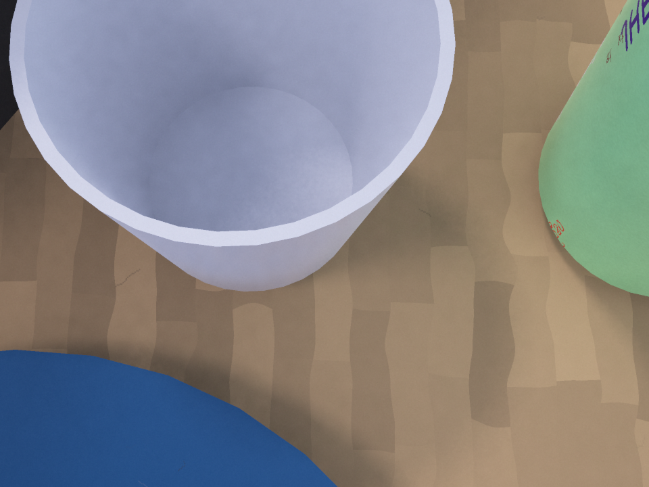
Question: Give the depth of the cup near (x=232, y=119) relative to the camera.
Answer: ~281 millimetres

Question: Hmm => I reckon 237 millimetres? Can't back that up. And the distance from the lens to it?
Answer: ~281 millimetres

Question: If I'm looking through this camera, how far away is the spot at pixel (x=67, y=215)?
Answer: ~275 millimetres

